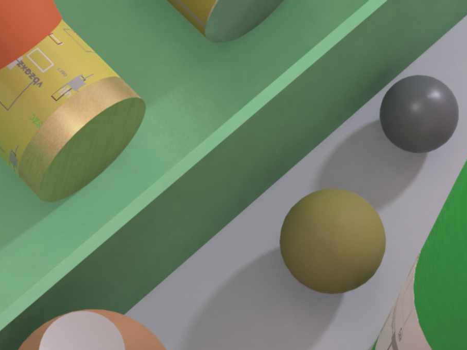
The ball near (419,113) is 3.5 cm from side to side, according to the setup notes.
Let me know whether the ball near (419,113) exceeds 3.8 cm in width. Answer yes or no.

no

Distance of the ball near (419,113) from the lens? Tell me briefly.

63 cm.

